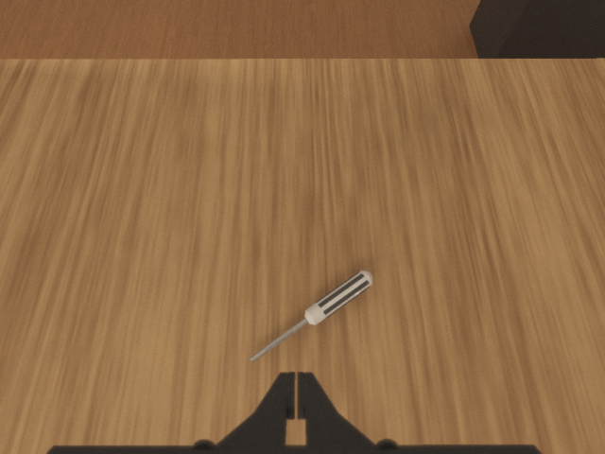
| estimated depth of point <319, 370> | 21.5 centimetres. |
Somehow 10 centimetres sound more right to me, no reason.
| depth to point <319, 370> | 21.5 centimetres. |
